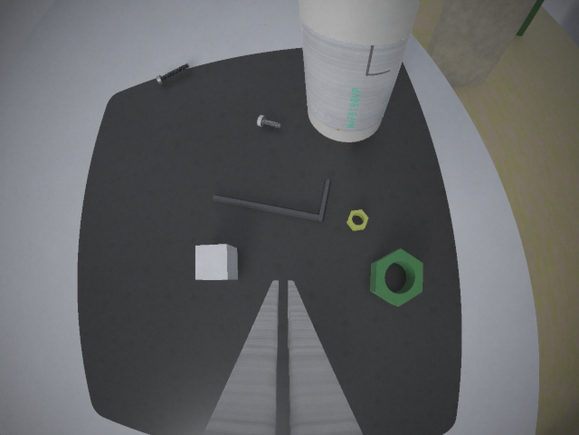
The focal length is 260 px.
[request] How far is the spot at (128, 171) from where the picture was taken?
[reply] 21cm.
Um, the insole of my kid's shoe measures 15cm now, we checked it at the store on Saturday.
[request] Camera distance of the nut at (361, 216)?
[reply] 17.5cm.
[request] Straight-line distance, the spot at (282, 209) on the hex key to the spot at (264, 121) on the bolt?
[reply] 7.5cm.
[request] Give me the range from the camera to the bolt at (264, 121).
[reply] 19.8cm.
